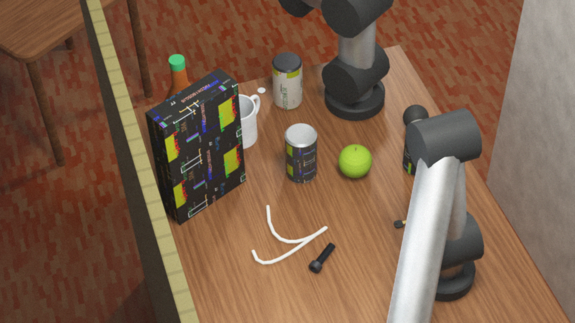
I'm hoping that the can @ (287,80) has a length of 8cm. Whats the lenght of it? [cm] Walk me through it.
Depth ≈ 210.3 cm
Endpoints: (286, 52), (288, 109)
Size in the image = sqrt((288 - 286)^2 + (109 - 52)^2) = 57 px
Focal length ≈ 950 px
Actual size = depth * size in the image / focal length = 210.3 * 57 / 950 = 12.6 cm
